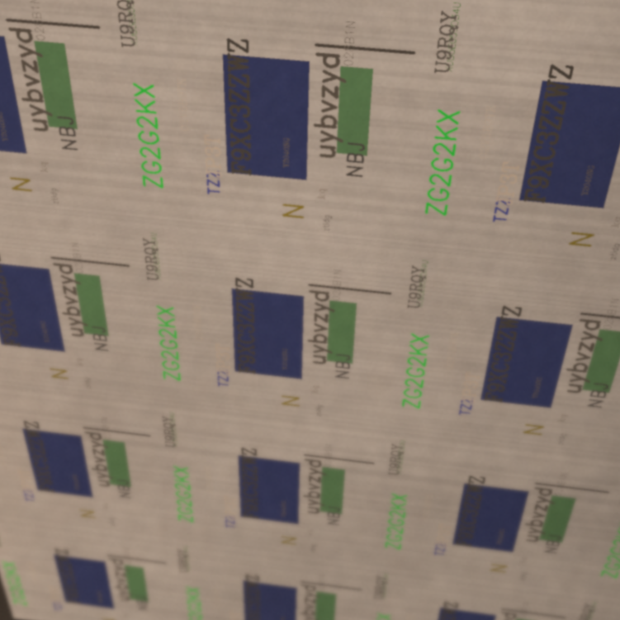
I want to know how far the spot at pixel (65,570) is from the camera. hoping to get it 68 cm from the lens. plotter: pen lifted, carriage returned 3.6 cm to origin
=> The depth is 34 cm.
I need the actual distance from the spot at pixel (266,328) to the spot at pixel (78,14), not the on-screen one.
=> Straight line: 8.7 cm.
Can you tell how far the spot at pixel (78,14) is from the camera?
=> Somewhere near 20.2 cm.
